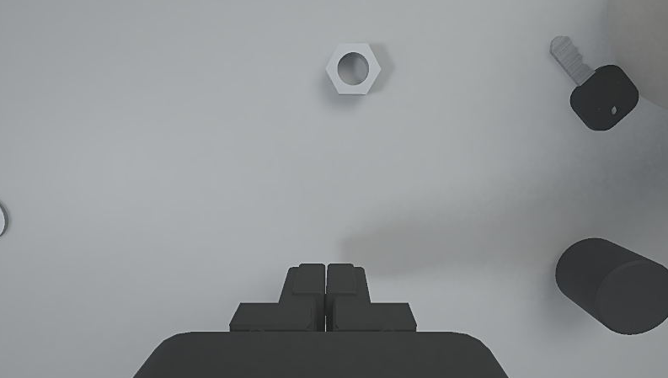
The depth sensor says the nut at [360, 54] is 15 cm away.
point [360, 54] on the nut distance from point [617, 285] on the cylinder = 14 cm
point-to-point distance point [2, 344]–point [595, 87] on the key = 30 cm
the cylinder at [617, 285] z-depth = 15 cm
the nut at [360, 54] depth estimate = 15 cm
